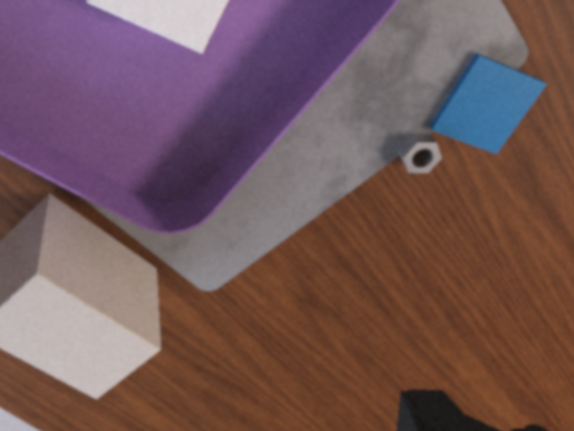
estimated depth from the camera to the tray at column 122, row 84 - 44.8 cm
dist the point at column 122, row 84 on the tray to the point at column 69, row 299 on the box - 14.6 cm
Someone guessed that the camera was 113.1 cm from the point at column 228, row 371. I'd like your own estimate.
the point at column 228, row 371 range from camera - 63.2 cm
